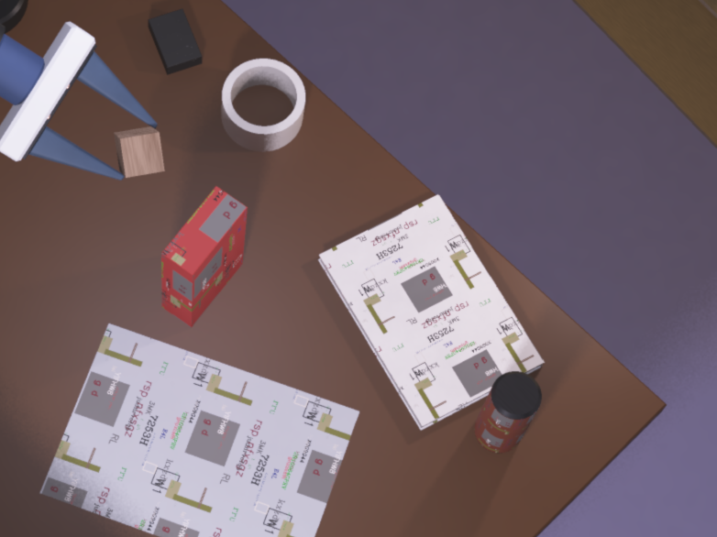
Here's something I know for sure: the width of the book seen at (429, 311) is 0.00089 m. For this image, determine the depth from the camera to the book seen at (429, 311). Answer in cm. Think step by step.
0.00089 m can't be right, so I'll go by the picture.
Real size ~ 15.9 cm
Opposite edges: (370, 346), (489, 275)
Size in the image = sqrt((489 - 370)**2 + (346 - 275)**2) = 139 px
Focal length ~ 2070 px
Distance = focal length * real size / size in the image = 2070 * 15.9 / 139 = 236.8 cm
